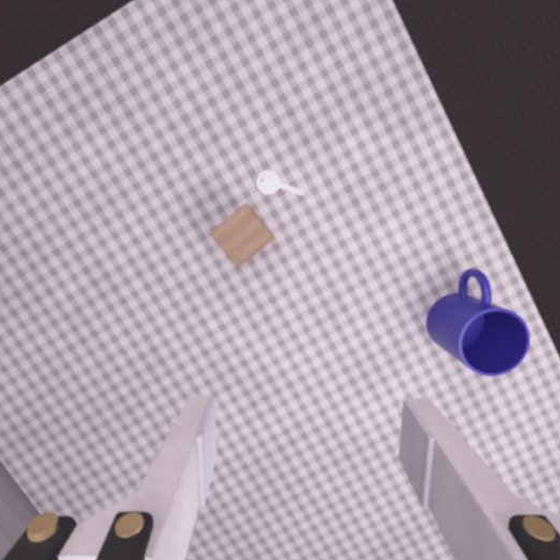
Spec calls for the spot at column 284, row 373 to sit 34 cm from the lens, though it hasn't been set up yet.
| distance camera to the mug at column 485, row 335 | 45 cm |
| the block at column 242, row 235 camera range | 38 cm |
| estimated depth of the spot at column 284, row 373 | 47 cm |
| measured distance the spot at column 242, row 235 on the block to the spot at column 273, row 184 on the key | 9 cm |
